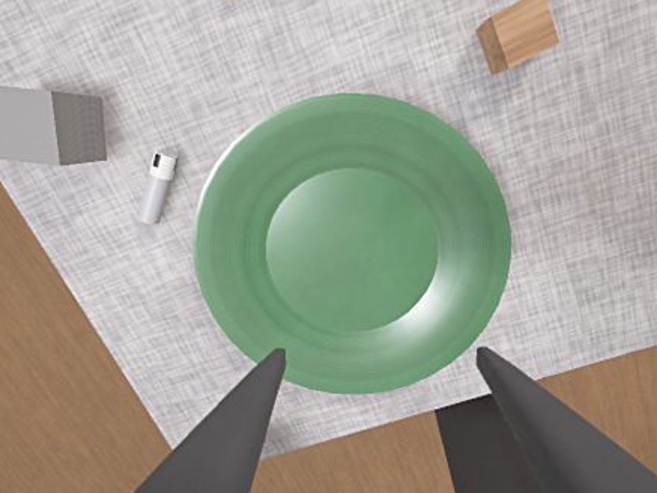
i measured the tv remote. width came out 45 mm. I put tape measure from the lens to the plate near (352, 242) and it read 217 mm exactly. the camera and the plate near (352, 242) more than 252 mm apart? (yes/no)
no

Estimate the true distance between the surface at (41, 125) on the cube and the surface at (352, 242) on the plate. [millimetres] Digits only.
162

